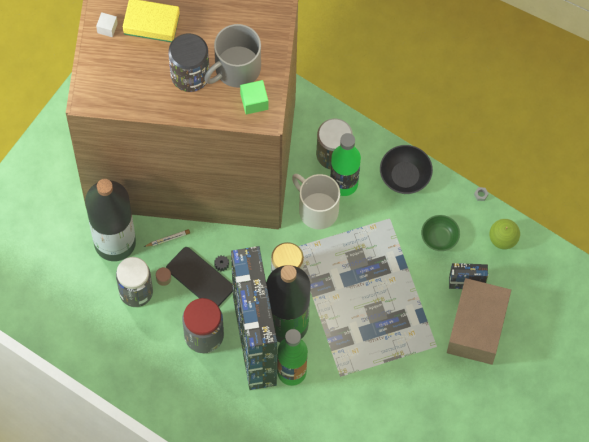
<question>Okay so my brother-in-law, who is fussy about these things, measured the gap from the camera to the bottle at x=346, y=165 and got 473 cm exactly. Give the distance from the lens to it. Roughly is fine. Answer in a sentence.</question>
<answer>The camera sees the bottle at x=346, y=165 at a depth of 473 cm.</answer>
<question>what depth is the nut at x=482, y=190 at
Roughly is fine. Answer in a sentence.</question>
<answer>The z-distance from the camera to the nut at x=482, y=190 is 488 cm.</answer>
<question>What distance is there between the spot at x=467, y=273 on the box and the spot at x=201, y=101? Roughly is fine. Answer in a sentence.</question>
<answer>The spot at x=467, y=273 on the box and the spot at x=201, y=101 are 74 cm apart.</answer>
